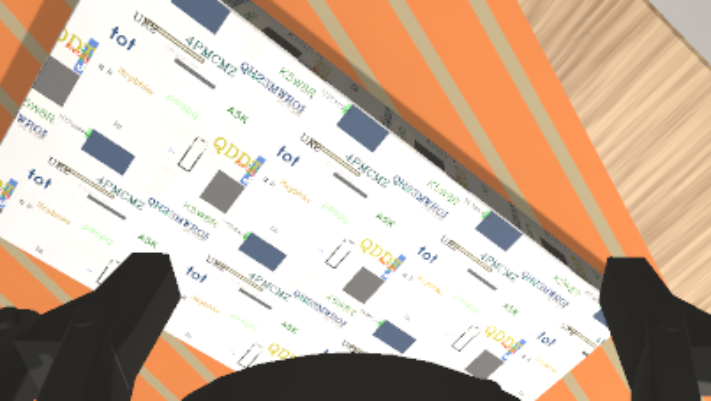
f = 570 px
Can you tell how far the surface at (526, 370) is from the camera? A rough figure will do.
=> Looks like 26cm.
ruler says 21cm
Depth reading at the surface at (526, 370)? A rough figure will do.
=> 21cm from the camera.
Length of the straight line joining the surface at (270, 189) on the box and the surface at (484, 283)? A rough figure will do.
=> I get 8cm.
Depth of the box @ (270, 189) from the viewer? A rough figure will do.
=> 19cm.
